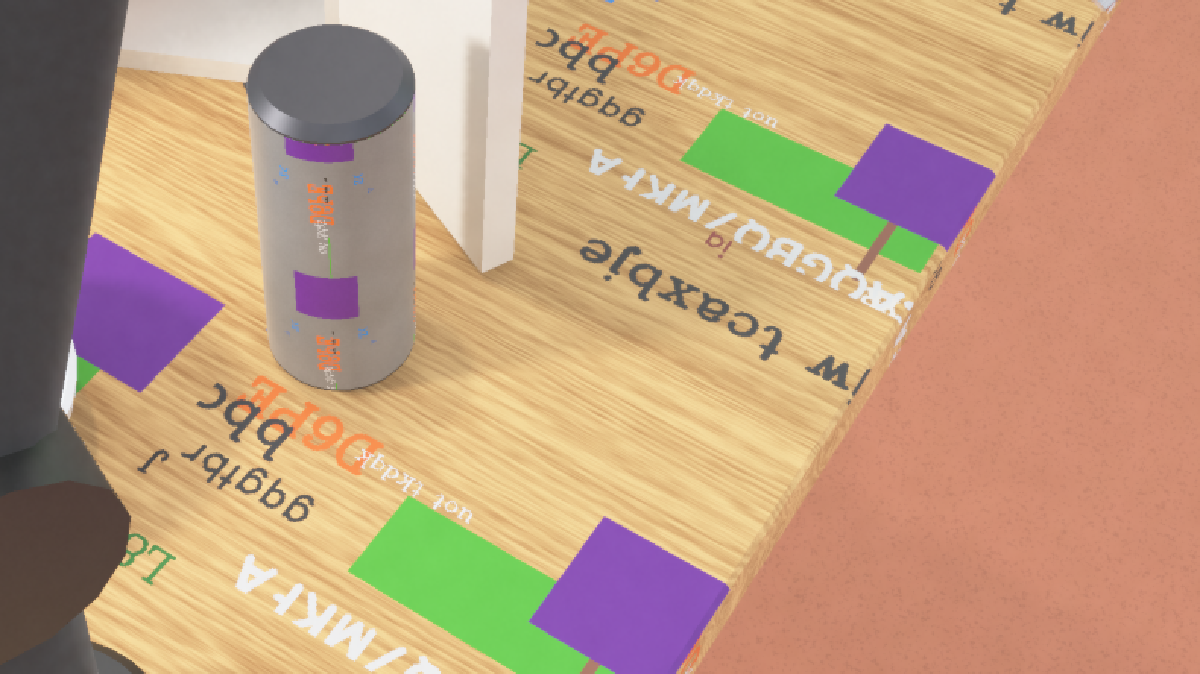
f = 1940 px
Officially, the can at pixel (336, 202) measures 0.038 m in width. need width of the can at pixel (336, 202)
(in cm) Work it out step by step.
Actual size = 3.8 cm, as given
So the width is 3.8 cm.
